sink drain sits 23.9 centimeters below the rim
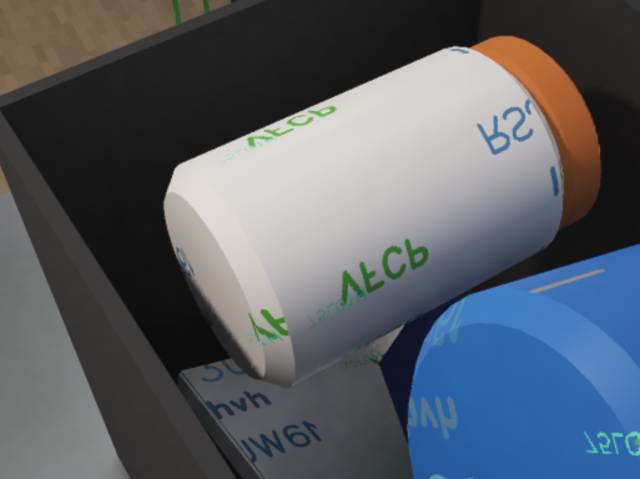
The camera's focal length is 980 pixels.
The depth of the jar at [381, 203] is 26.6 centimeters.
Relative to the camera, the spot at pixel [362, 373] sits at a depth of 41.2 centimeters.
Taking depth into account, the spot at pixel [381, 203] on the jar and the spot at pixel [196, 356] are 19.7 centimeters apart.
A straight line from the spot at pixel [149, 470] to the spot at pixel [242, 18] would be 15.9 centimeters long.
